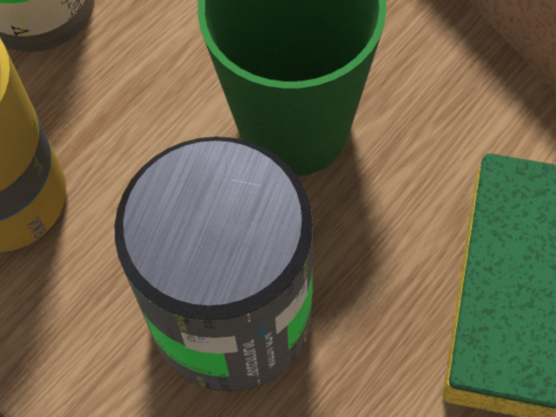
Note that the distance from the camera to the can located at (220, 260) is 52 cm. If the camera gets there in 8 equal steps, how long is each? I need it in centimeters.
6.5 cm.
